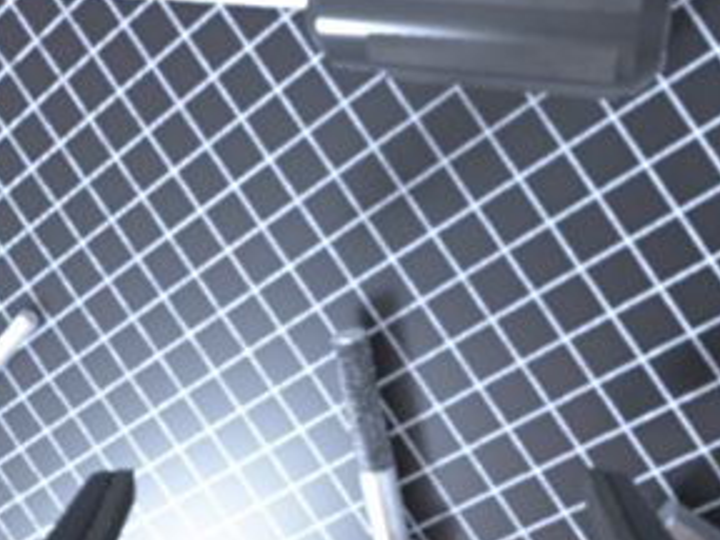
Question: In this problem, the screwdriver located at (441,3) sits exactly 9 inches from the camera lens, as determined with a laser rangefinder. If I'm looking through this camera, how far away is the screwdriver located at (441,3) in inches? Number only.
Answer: 9

